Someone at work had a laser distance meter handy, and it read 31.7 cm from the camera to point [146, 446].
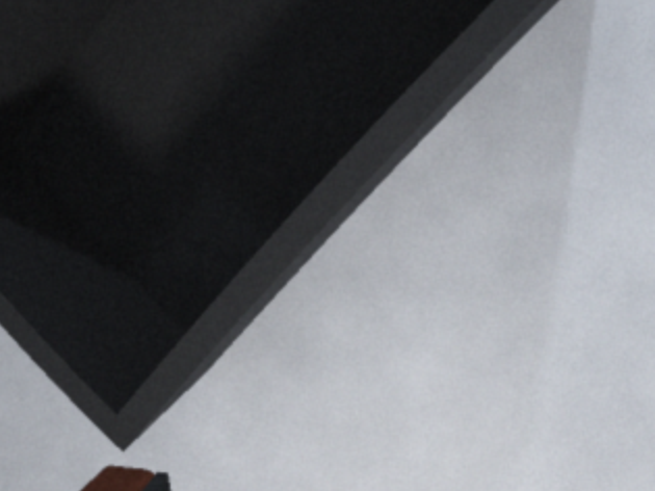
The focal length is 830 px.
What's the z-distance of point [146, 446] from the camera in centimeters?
Using the given value, 31.7 cm.
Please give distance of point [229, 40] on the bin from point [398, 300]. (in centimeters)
Straight line: 10.5 cm.
